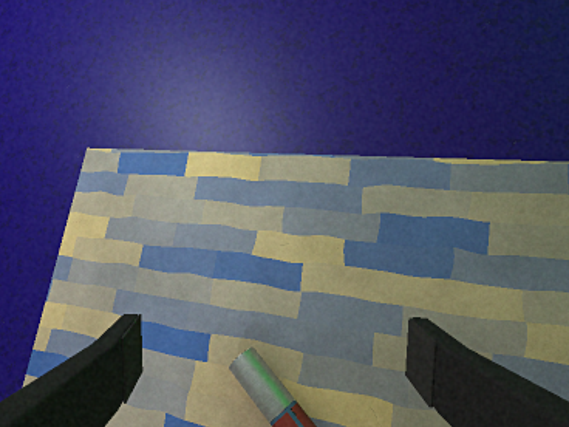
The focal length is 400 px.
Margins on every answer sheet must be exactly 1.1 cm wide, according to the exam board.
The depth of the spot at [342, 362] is 25.8 cm.
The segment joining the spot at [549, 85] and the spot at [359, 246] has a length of 16.1 cm.
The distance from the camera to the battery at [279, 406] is 23.9 cm.
